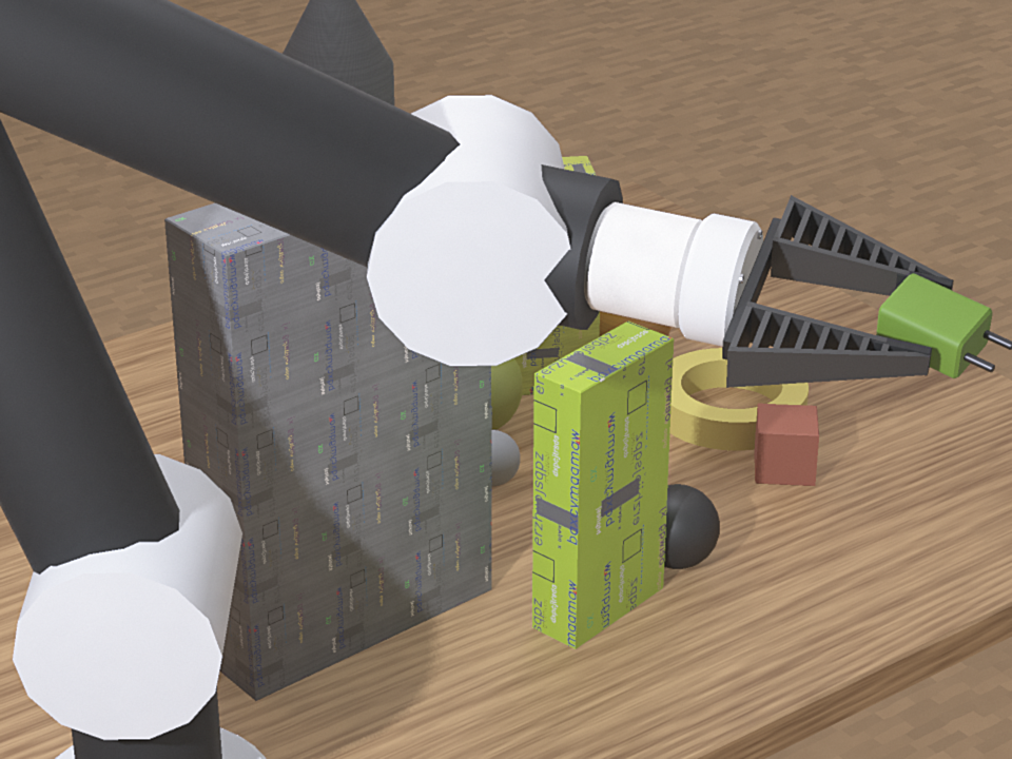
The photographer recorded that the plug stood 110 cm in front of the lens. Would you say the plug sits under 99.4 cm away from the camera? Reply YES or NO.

NO

